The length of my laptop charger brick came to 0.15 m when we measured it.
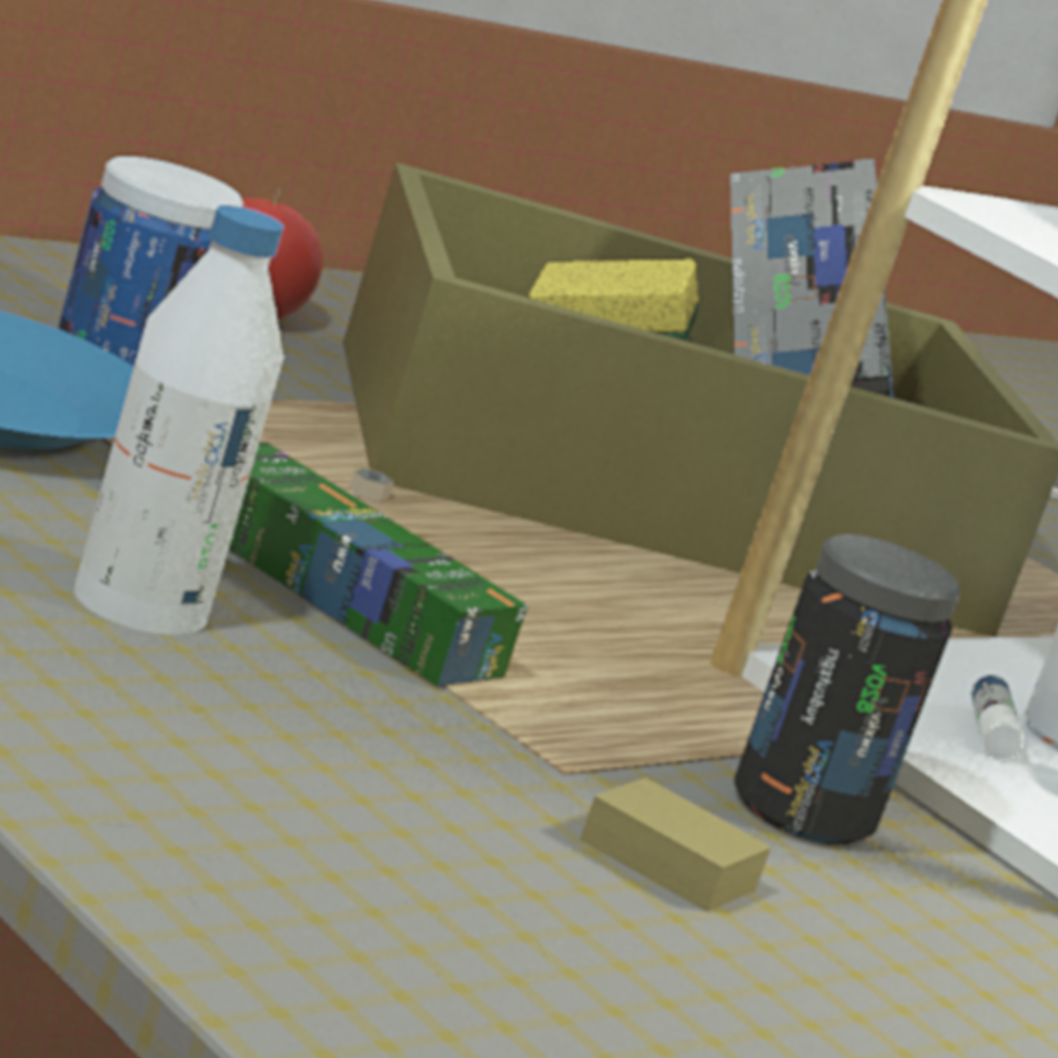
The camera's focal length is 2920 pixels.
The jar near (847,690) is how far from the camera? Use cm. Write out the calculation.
Actual span ≈ 14.0 cm
Edges: (796, 834), (899, 546)
Apparent span = √((899 - 796)² + (834 - 546)²) = 306 px
Distance = focal length × actual span / apparent span = 2920 × 14.0 / 306 = 133.6 cm
